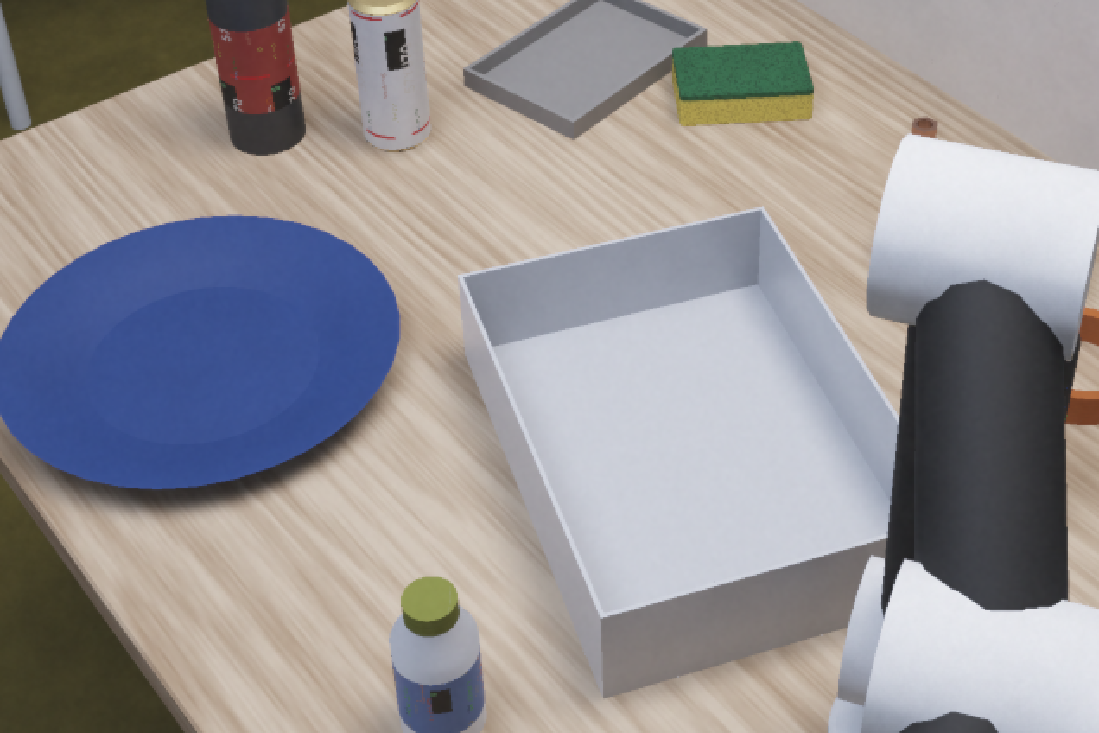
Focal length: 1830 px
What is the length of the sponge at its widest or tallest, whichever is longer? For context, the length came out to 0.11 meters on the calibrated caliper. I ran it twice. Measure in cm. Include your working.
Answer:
Physical size = 11.0 cm (as stated)
There's nothing to calculate: the length is 11.0 cm.
